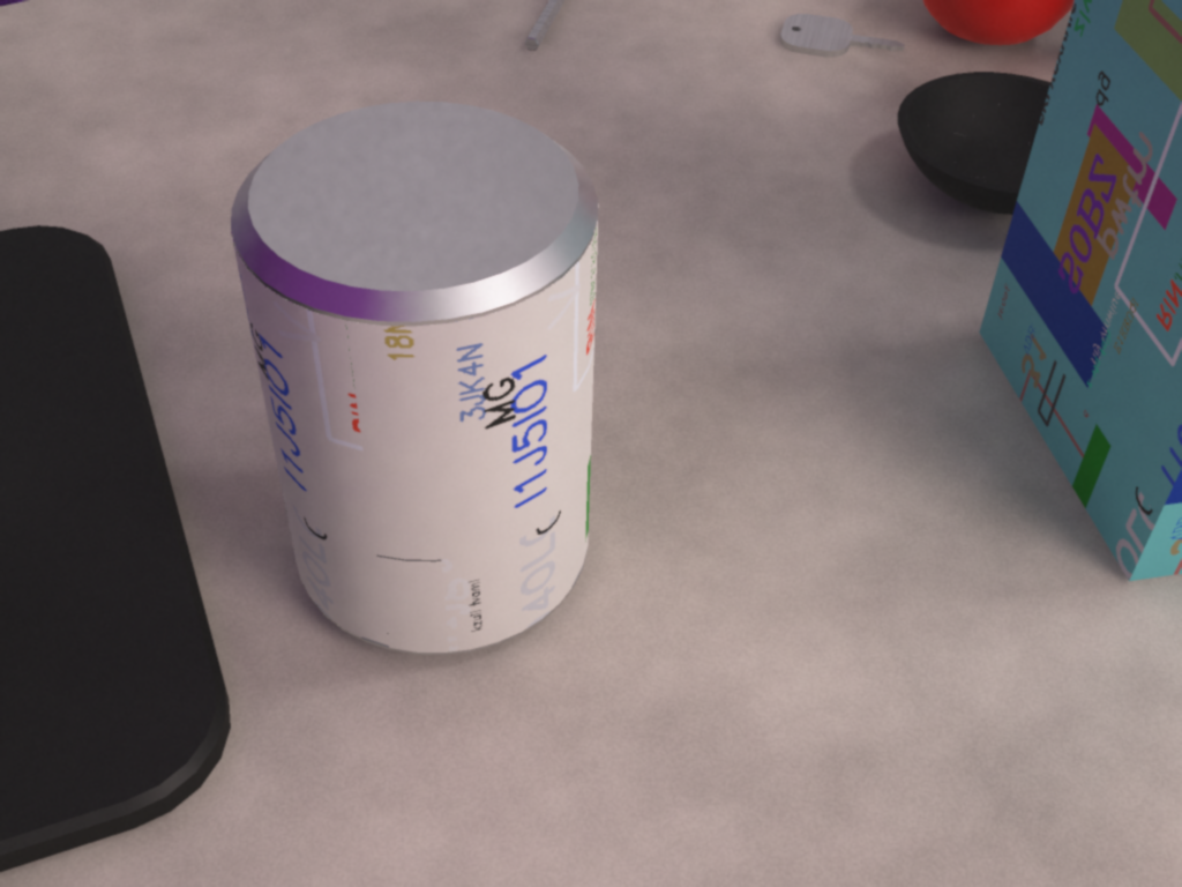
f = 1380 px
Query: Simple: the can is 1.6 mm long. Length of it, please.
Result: I think there's been a mix-up: it looks like 125 mm, not 1.6 mm.
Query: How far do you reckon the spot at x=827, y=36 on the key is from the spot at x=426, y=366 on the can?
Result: Approx. 339 mm
